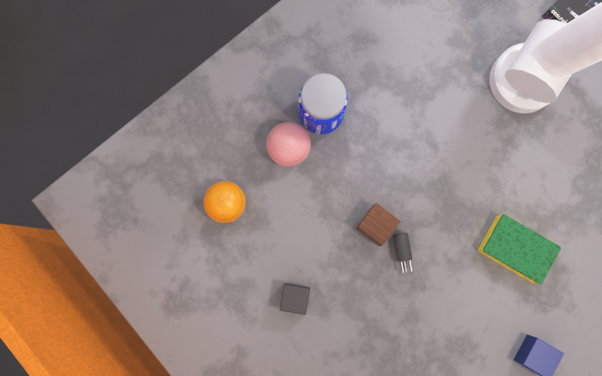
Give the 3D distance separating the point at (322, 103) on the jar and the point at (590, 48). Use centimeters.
34.3
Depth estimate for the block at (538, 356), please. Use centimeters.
91.8
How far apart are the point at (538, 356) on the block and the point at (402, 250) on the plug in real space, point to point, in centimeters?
24.4
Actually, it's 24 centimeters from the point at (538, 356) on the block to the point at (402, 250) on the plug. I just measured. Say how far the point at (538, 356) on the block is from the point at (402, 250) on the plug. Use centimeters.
24
